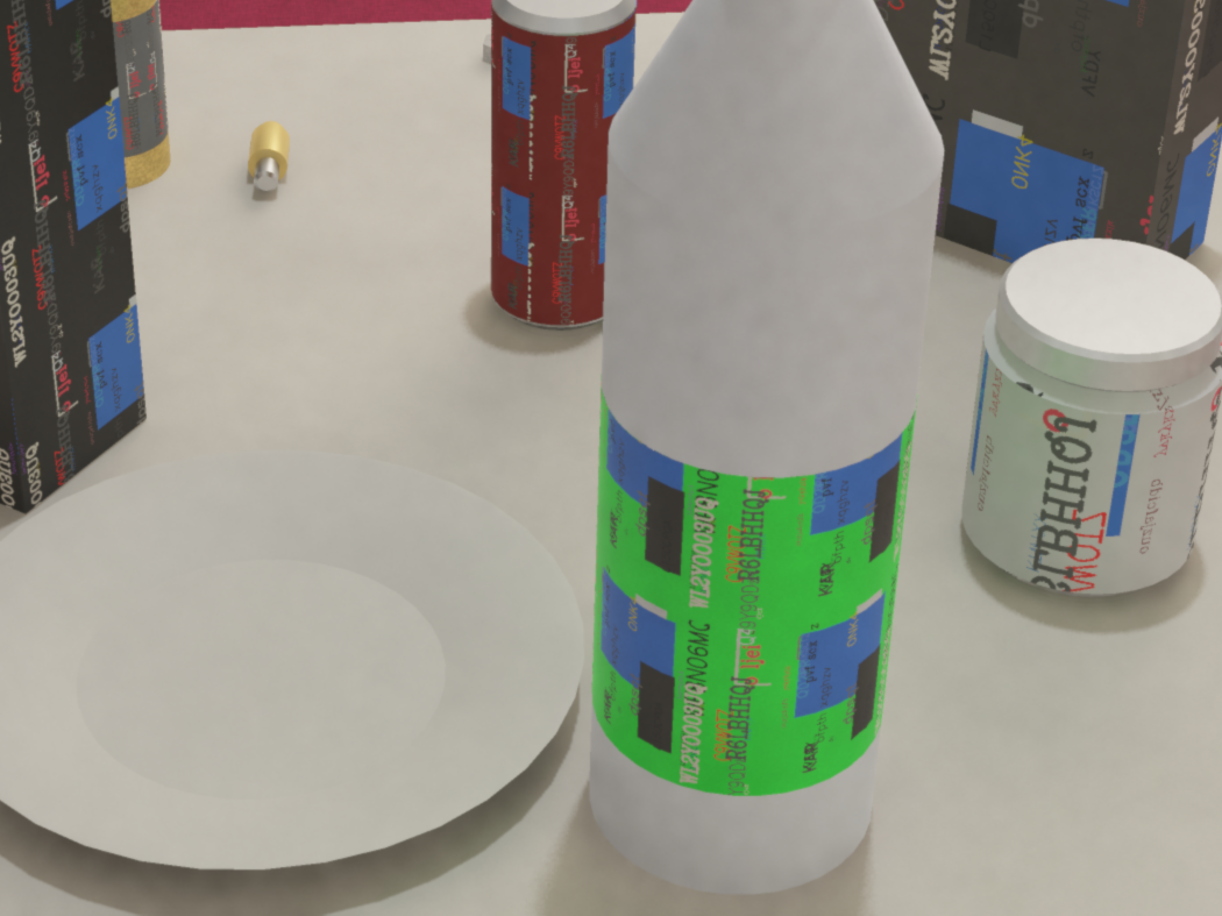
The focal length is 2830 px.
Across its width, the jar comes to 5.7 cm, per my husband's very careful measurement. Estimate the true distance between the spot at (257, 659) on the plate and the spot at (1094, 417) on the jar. I get 20.7 cm.
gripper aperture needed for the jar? 5.7 cm wide.
